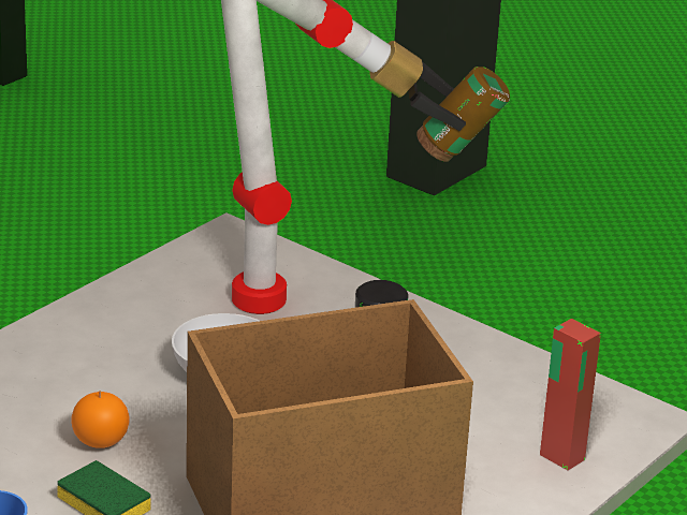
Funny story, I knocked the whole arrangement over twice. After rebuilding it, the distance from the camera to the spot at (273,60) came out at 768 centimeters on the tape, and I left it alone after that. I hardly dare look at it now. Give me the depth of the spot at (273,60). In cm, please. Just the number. 768
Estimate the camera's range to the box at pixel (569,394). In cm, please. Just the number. 328
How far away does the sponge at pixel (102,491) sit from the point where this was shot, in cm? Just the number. 318
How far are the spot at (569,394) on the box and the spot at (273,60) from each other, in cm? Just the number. 455
